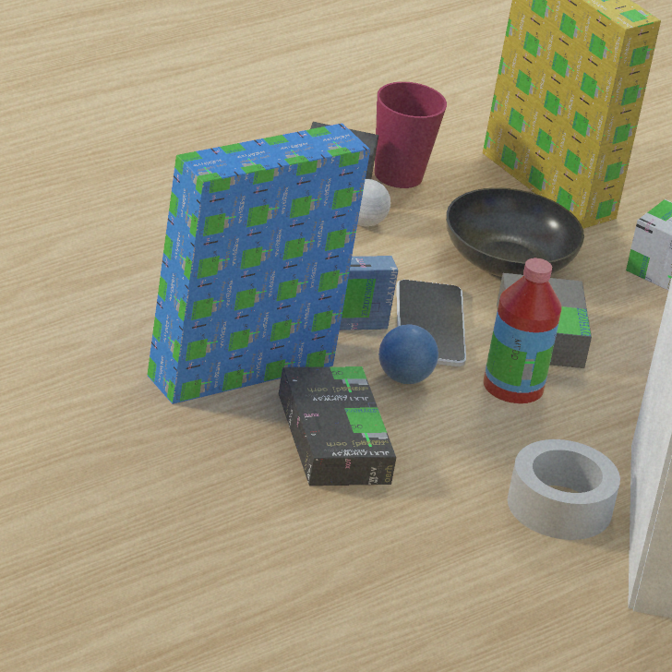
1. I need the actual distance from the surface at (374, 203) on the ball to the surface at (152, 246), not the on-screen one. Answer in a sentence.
Going straight from the surface at (374, 203) on the ball to the surface at (152, 246) covers 27 centimeters.
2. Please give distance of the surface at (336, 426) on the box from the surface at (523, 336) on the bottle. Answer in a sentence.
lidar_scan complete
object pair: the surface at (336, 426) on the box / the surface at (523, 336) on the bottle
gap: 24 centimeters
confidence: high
The surface at (336, 426) on the box and the surface at (523, 336) on the bottle are 24 centimeters apart.
